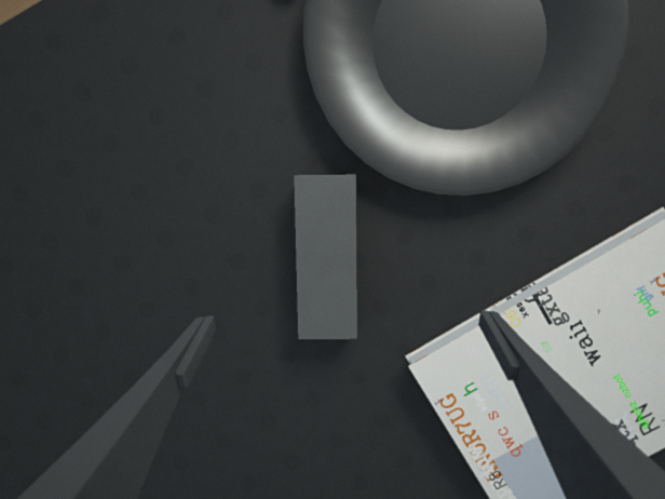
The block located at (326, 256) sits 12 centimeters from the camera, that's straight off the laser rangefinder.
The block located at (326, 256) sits 12 centimeters from the camera.
